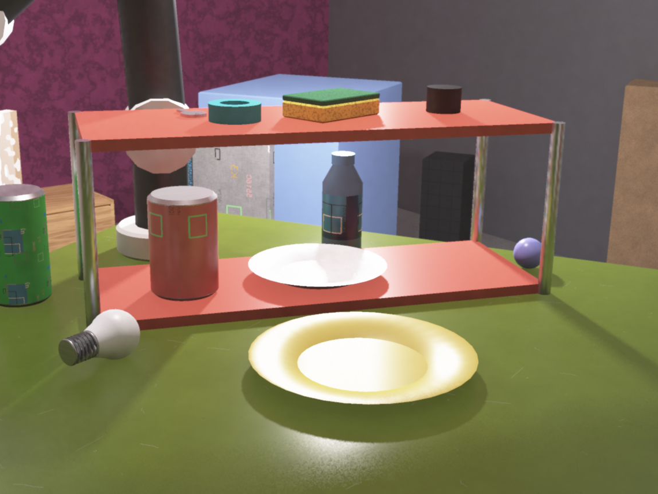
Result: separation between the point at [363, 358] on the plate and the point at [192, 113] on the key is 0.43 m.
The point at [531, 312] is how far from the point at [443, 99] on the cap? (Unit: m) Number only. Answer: 0.327
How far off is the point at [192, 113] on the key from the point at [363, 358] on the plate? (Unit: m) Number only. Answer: 0.43
